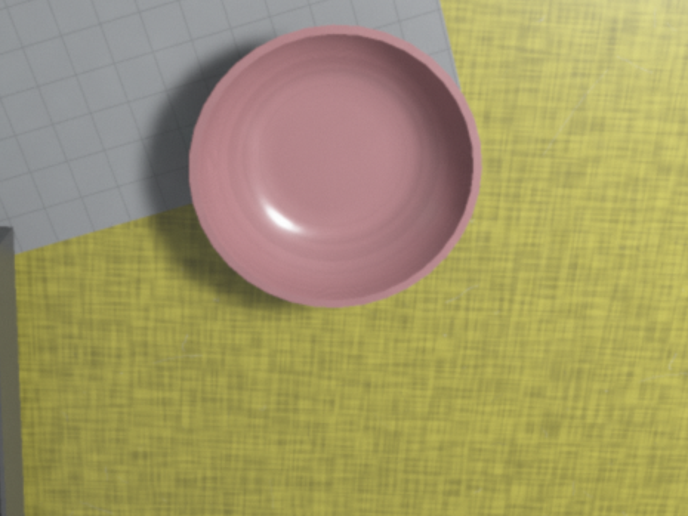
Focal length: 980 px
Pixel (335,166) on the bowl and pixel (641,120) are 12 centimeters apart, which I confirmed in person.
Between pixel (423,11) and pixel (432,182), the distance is 6.4 centimeters.
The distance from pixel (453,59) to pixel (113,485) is 23.2 centimeters.
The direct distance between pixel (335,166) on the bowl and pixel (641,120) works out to 12 centimeters.
